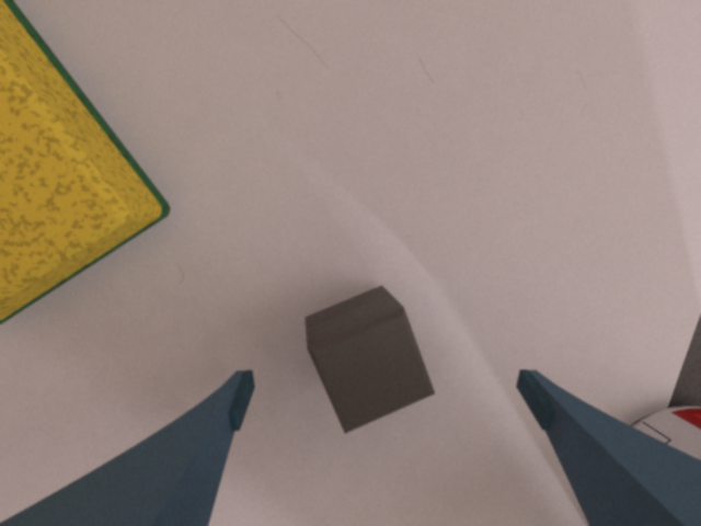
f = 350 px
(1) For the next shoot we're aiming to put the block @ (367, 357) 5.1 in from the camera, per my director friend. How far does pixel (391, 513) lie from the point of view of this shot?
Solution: around 5.3 in
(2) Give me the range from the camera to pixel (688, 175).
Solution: around 5 in
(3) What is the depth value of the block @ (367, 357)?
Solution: around 3.6 in
